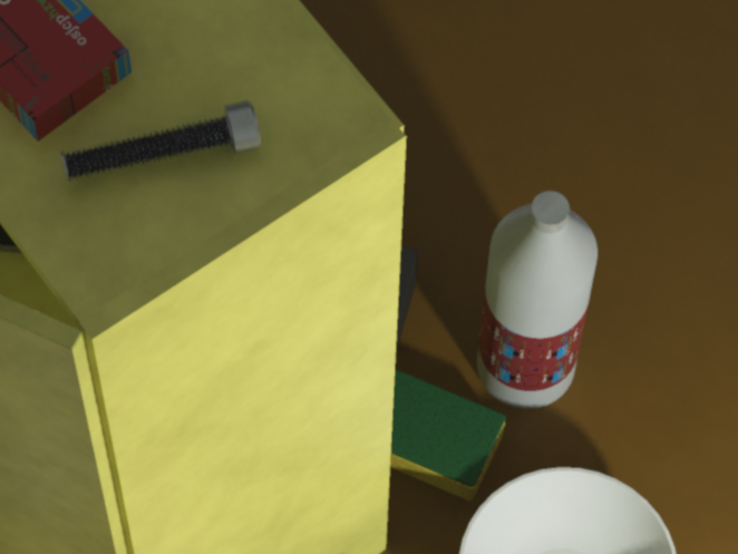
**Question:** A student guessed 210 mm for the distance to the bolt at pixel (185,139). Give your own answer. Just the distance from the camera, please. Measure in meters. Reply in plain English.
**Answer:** Relative to the camera, the bolt at pixel (185,139) sits at a depth of 1.68 m.

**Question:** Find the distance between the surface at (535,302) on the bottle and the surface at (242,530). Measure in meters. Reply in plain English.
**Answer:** A straight line from the surface at (535,302) on the bottle to the surface at (242,530) would be 0.32 m long.

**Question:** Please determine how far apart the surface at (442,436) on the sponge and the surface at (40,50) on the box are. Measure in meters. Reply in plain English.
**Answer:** Measured point to point, the surface at (442,436) on the sponge and the surface at (40,50) on the box are 0.8 m apart.

